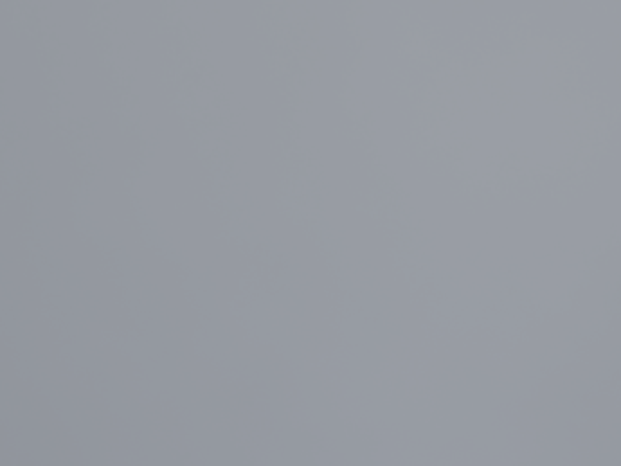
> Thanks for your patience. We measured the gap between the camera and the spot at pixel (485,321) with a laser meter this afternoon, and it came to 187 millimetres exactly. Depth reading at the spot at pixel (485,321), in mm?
Based on your figure, 187 millimetres.
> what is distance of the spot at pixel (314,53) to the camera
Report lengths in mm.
The depth is 172 millimetres.
